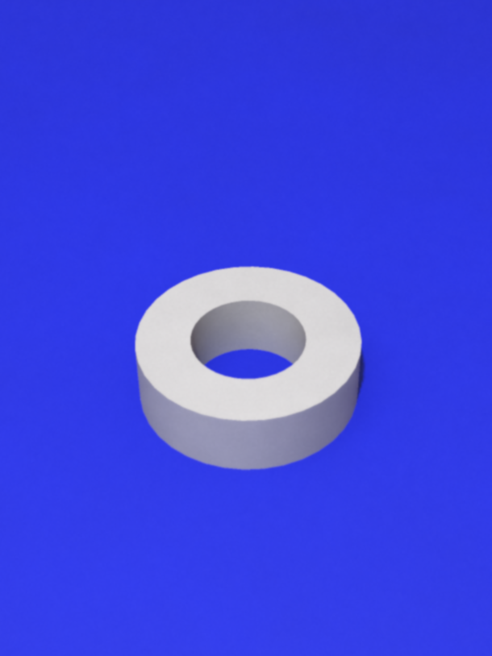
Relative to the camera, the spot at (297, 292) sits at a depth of 347 mm.
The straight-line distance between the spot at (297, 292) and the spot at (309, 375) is 34 mm.
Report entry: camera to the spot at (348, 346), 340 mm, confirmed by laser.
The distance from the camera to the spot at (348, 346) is 340 mm.
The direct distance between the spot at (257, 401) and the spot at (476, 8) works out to 275 mm.
